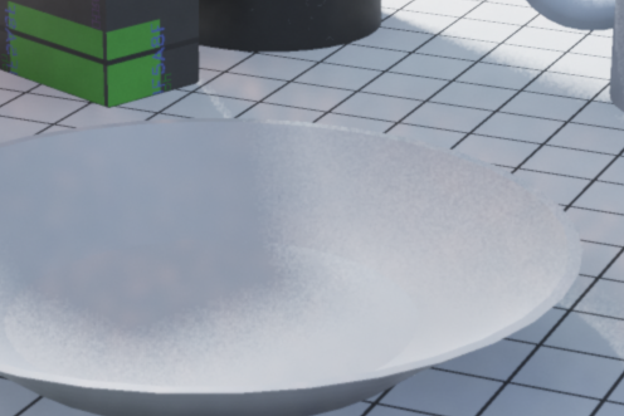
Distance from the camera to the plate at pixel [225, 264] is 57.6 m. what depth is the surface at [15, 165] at 59.3 cm
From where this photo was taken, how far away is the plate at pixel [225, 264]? I think there's been a mix-up: it looks like 57.6 cm, not 57.6 m.
